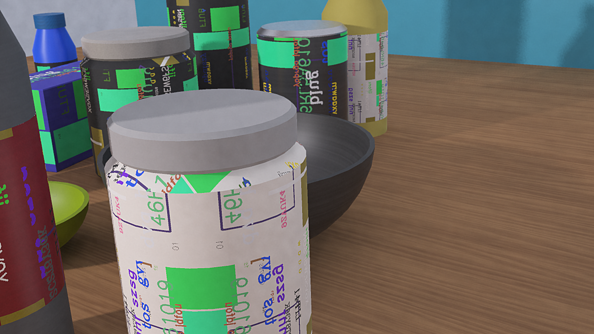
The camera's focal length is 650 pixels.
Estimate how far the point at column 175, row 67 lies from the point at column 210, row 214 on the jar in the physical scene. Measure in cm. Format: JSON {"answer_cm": 27.5}
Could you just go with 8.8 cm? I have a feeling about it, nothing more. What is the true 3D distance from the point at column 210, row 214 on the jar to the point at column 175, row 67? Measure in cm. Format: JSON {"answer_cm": 27.5}
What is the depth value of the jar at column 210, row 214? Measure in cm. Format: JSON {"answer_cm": 22.8}
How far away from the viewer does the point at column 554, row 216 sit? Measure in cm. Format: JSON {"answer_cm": 42.3}
